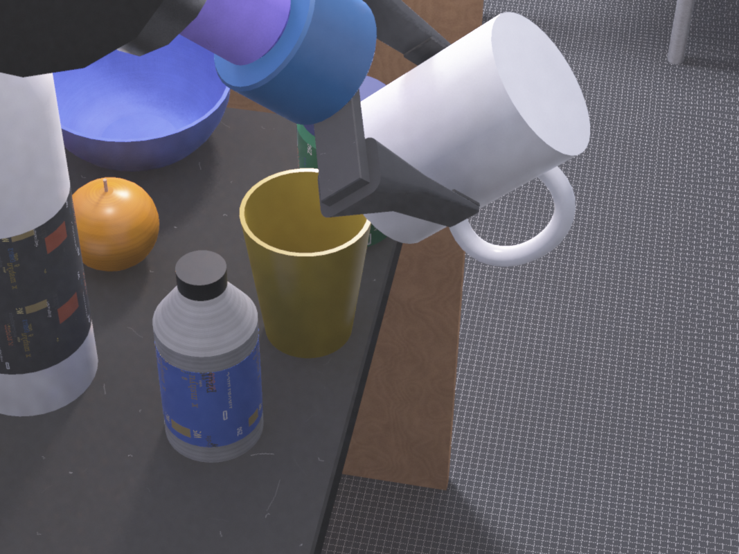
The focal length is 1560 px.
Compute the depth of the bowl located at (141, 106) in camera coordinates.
Approx. 1.245 m.
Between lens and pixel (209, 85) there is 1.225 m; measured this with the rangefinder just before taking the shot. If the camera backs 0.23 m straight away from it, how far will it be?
1.455 m.
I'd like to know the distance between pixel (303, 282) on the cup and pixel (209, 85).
Approx. 0.291 m.
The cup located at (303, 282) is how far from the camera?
Approx. 0.993 m.
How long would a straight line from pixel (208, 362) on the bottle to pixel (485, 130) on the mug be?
Approx. 0.305 m.
